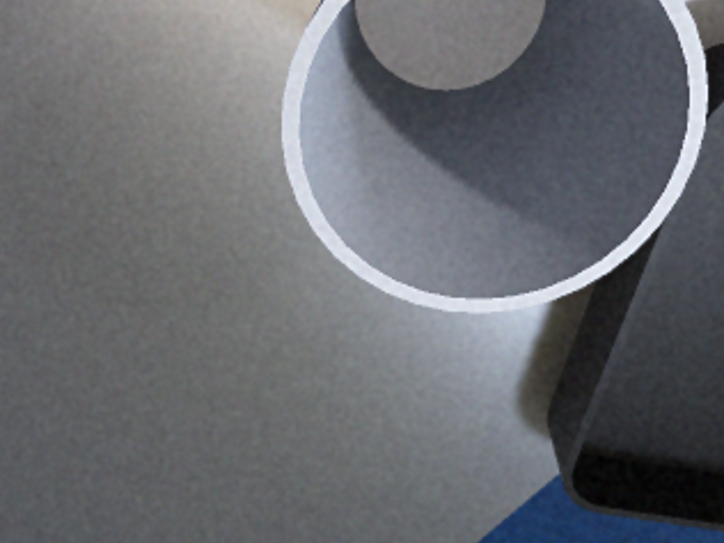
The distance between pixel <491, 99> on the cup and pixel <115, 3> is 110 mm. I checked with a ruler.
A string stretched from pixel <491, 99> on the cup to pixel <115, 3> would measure 110 mm.
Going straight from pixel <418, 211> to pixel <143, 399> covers 158 mm.
